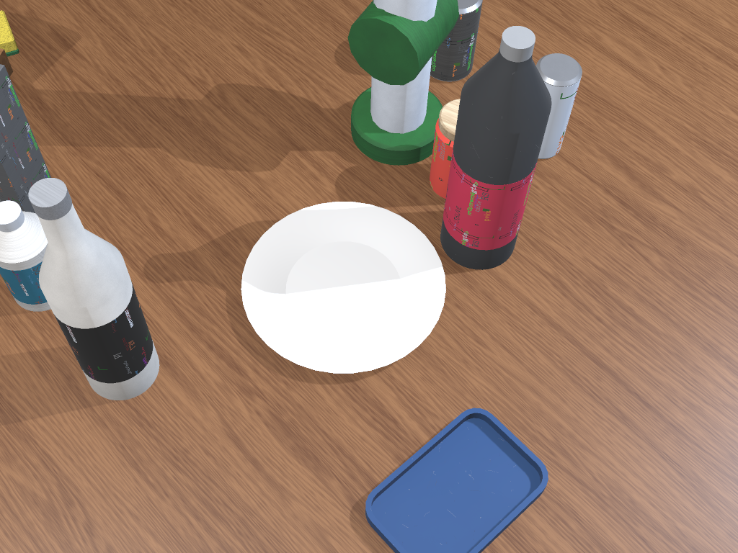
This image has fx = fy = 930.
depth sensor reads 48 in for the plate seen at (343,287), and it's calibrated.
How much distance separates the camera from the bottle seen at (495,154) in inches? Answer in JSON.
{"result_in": 41.3}
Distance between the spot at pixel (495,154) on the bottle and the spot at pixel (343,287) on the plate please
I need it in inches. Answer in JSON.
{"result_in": 11.3}
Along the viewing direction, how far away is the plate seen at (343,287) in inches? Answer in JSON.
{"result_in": 48}
